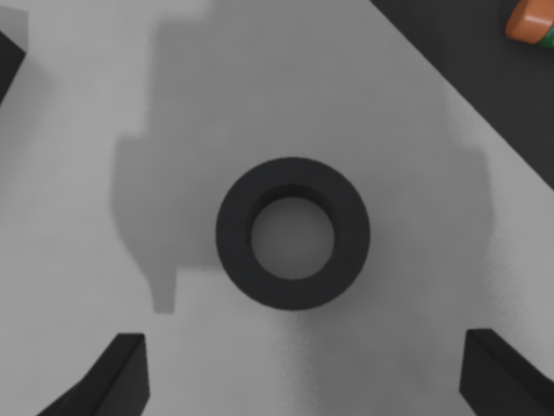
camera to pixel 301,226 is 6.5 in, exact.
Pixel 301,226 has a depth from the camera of 6.5 in.
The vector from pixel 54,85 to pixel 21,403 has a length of 6.2 in.
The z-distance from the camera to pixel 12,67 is 7.4 in.
